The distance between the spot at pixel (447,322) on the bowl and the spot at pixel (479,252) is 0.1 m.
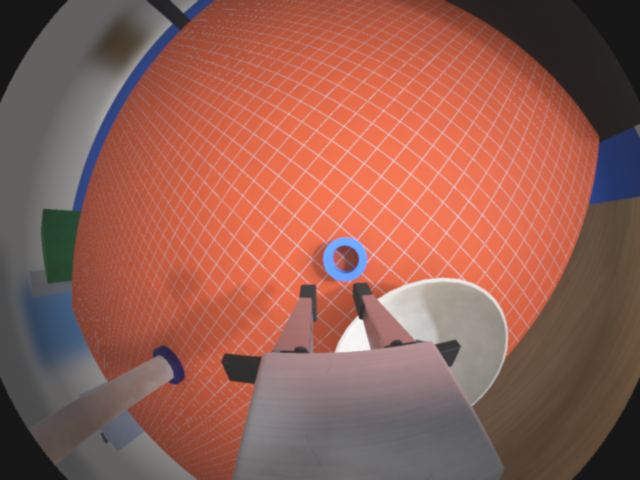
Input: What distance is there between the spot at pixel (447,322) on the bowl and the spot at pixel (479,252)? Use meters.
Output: 0.1 m.
